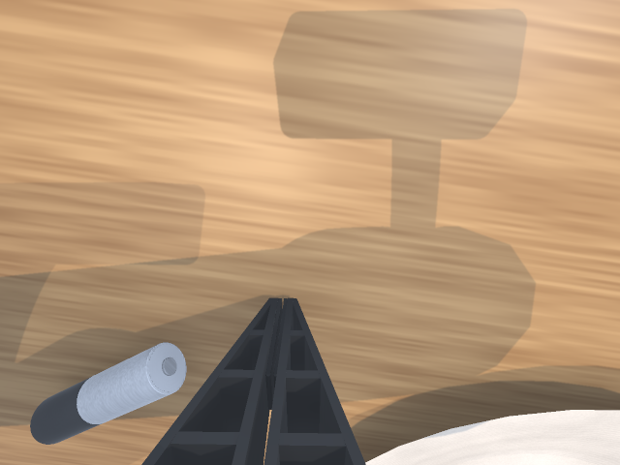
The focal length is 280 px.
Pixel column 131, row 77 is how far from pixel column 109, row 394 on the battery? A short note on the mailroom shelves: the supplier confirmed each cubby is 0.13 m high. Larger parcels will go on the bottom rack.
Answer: 0.12 m
